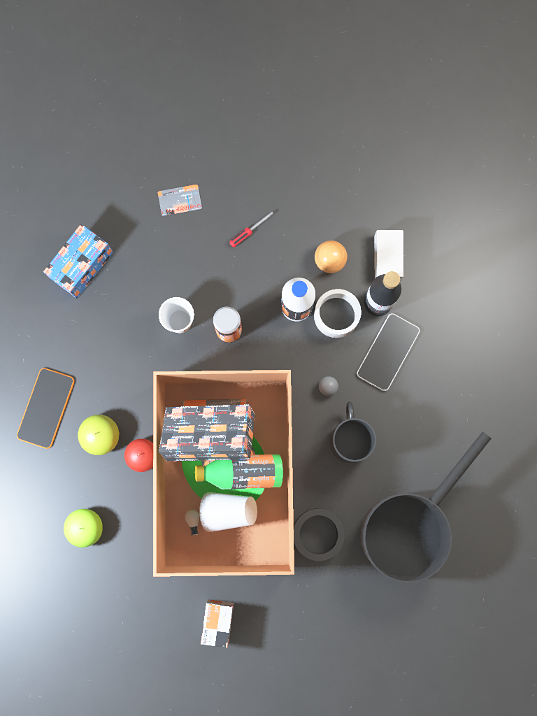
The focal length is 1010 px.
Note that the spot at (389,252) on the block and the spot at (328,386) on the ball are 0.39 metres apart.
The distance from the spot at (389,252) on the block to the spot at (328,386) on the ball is 0.39 metres.
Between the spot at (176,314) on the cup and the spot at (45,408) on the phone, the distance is 0.43 metres.
